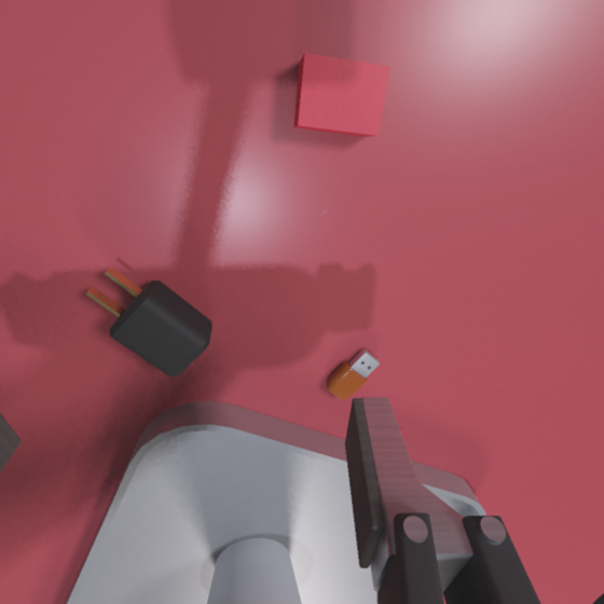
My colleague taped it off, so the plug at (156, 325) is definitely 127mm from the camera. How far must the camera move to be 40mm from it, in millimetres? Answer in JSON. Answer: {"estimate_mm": 87}
